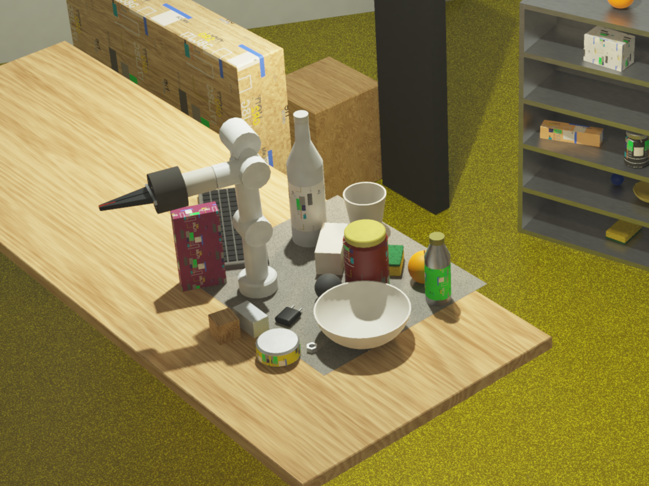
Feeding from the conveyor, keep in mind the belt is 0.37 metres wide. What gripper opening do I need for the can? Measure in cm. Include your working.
Distance from the camera ≈ 313.7 cm
Opposite edges: (256, 347), (300, 347)
Size in pixels = 300 - 256 = 44 px
Focal length ≈ 1650 px
Actual size = distance from the camera · size in pixels / focal length = 313.7 · 44 / 1650 = 8.4 cm
